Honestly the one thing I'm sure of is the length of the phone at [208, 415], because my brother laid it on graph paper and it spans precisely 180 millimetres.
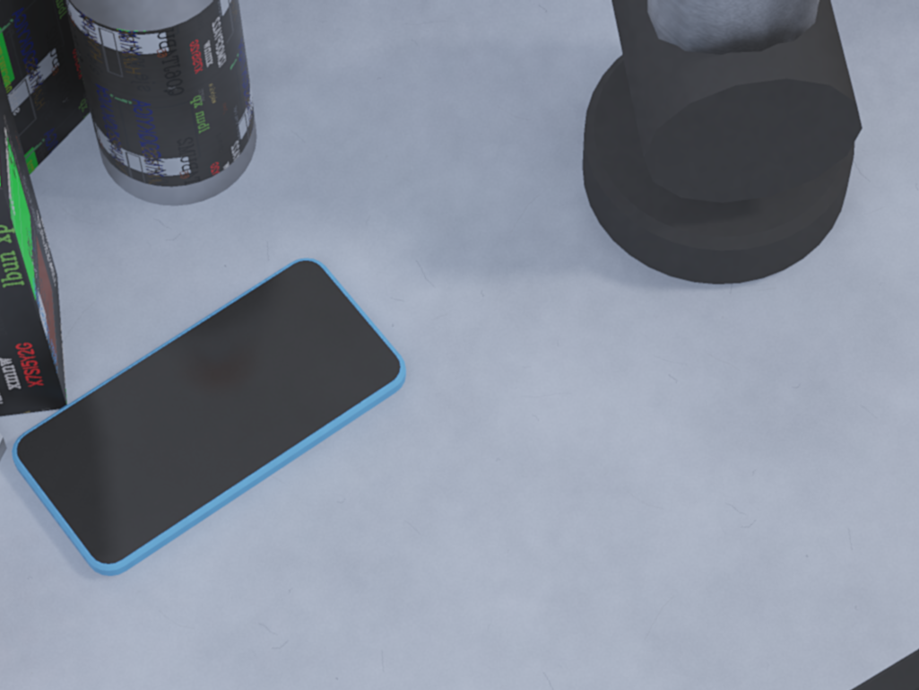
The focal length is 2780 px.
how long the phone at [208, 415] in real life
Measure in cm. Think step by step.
Real span = 18.0 cm (from the question)
So the length is 18.0 cm.
